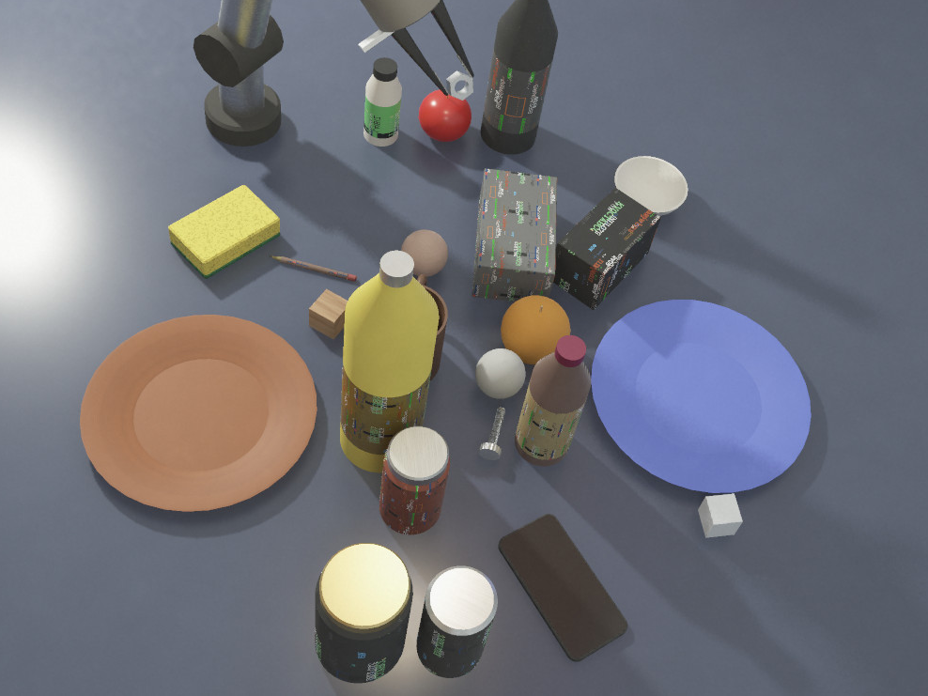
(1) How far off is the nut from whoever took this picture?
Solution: ~1.25 metres.
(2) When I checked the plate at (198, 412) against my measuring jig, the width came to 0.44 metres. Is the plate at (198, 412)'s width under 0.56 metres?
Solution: Yes.
